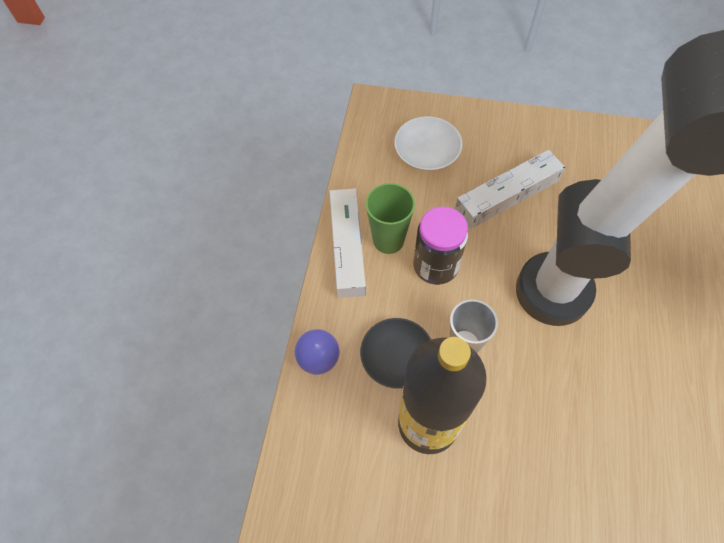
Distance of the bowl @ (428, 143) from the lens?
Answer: That's 107.4cm.
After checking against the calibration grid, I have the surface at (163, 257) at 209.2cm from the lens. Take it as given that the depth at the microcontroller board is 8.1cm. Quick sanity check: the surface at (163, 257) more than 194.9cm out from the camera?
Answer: yep
